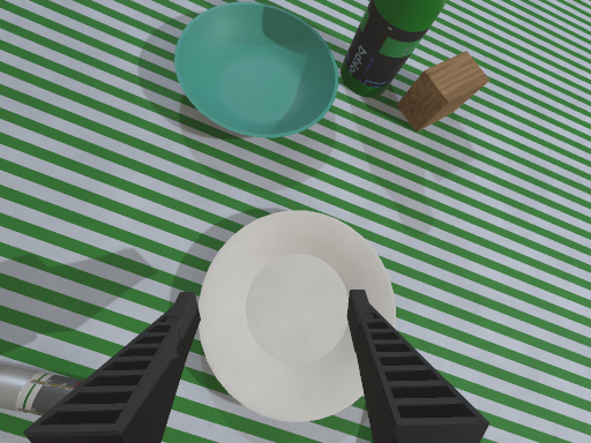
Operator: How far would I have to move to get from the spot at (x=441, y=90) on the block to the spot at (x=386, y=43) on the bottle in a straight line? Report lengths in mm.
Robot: about 65 millimetres
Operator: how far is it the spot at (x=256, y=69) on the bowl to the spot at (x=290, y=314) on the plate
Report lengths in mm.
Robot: about 226 millimetres
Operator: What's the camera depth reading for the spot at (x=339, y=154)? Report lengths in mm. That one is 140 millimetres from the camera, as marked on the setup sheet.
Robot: 140 millimetres
